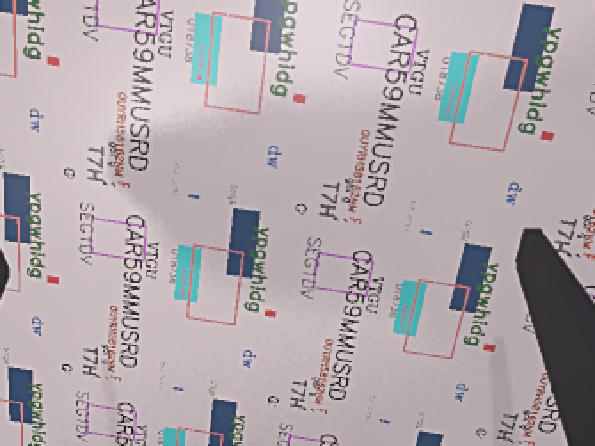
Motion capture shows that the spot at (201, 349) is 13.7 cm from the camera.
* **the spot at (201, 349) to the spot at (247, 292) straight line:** 1.8 cm
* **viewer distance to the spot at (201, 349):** 13.7 cm
